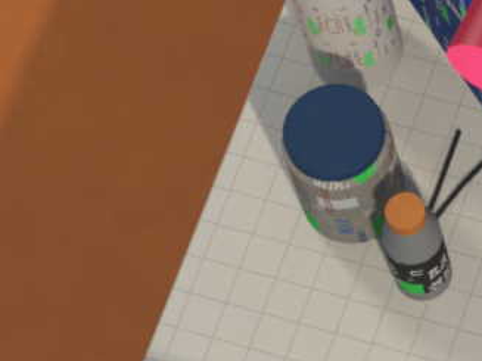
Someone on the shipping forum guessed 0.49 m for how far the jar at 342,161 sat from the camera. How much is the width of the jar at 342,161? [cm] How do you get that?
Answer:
Depth ≈ 251.3 cm
Edges: (292, 181), (394, 147)
Apparent size = √((394 - 292)² + (181 - 147)²) = 108 px
Focal length ≈ 3300 px
Physical size = depth · apparent size / focal length = 251.3 · 108 / 3300 = 8.2 cm
